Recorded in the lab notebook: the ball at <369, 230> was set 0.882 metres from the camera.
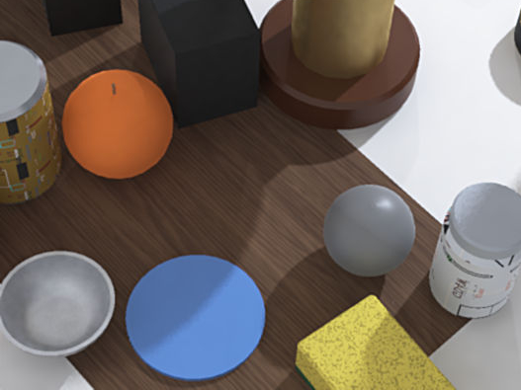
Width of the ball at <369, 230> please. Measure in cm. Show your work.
Distance from the camera = 88.2 cm (from the question)
Edges: (323, 230), (414, 230)
Size in pixels = 414 − 323 = 91 px
Focal length ≈ 1240 px
Real size = distance from the camera × size in pixels / focal length = 88.2 × 91 / 1240 = 6.5 cm
